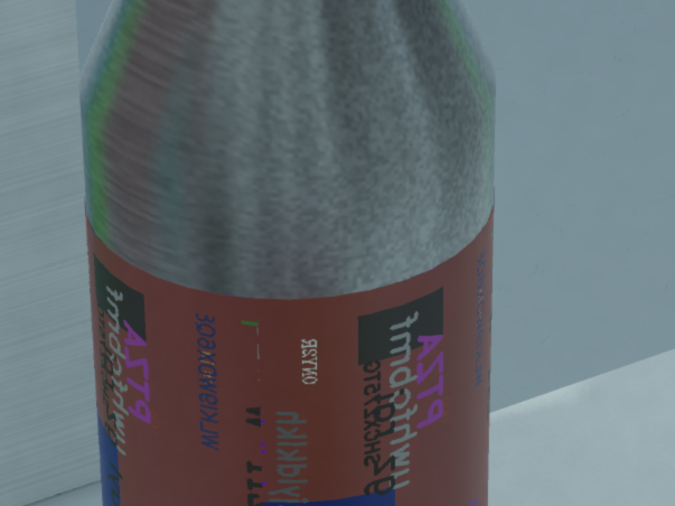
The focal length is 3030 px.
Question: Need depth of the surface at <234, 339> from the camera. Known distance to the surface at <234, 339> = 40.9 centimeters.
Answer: The camera depth at the surface at <234, 339> is 40.9 centimeters.

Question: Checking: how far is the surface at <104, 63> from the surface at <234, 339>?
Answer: From the surface at <104, 63> to the surface at <234, 339> it is 4.1 centimeters.

